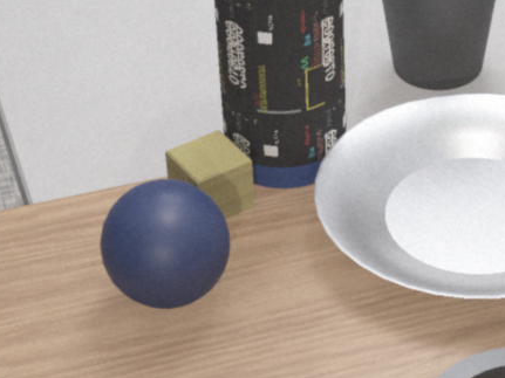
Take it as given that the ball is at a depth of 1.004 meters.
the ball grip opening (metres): 0.065
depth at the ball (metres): 1.004
